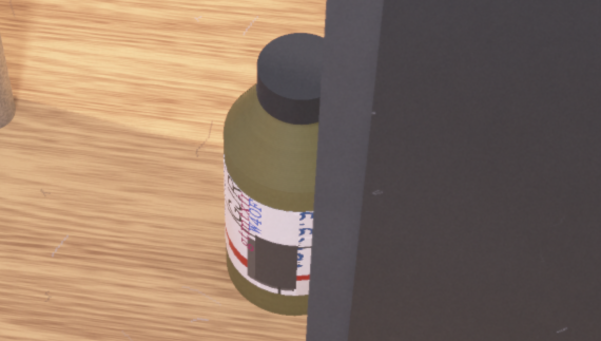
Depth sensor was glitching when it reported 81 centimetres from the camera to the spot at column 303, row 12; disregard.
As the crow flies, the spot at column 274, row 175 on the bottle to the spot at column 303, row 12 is 18 centimetres.
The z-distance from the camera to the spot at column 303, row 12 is 66 centimetres.
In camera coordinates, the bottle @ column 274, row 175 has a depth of 49 centimetres.
